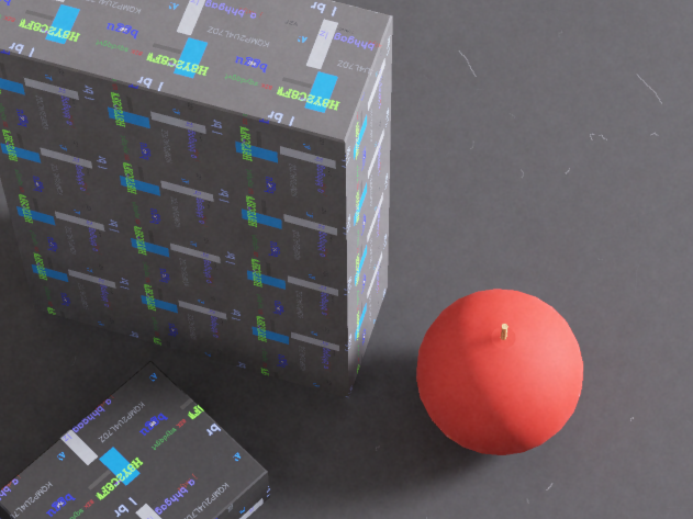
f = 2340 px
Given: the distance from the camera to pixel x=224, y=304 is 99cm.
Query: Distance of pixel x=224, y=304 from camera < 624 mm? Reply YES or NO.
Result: NO
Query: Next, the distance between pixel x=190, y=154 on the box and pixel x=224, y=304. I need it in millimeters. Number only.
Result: 120
